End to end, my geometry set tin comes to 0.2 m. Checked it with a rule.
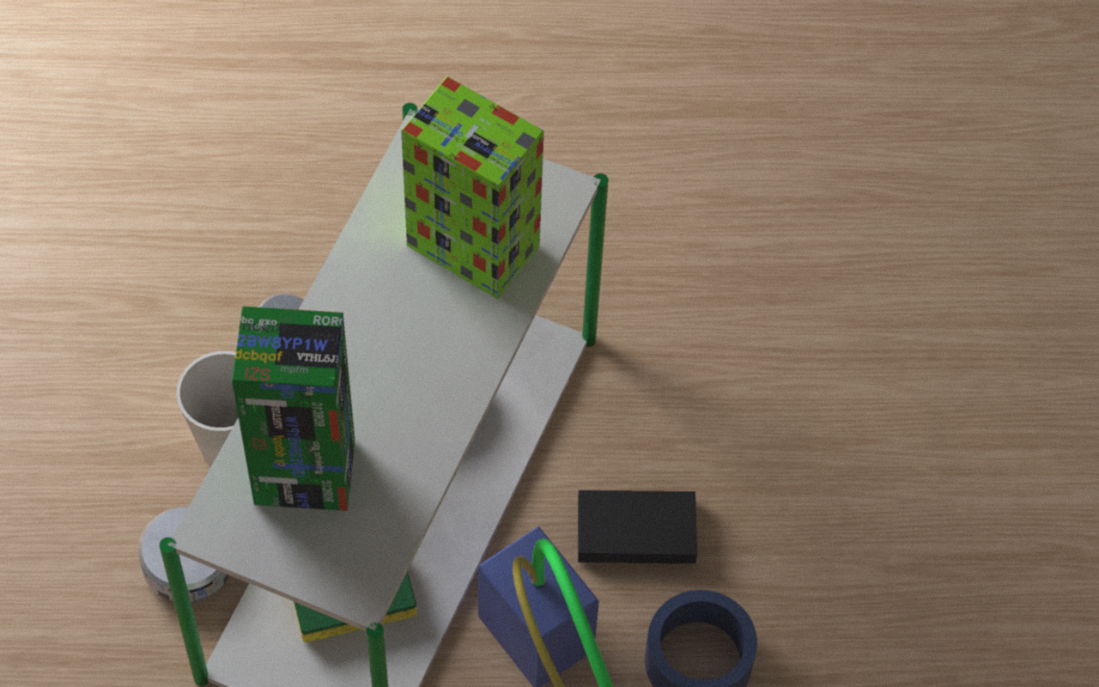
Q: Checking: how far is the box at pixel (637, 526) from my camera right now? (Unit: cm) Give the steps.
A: Physical size ≈ 10.9 cm
Opposite edges: (578, 526), (696, 527)
Size in the image = sqrt((696 - 578)^2 + (527 - 526)^2) = 118 px
Focal length ≈ 2560 px
Depth = focal length * physical size / size in the image = 2560 * 10.9 / 118 = 236.5 cm
